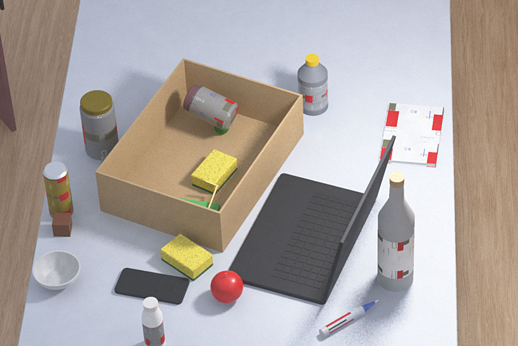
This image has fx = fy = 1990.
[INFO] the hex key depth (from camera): 4.32 m
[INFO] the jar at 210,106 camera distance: 4.43 m
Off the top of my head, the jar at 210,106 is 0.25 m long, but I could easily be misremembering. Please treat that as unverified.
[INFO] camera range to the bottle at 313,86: 4.48 m
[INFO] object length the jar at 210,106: 0.12 m
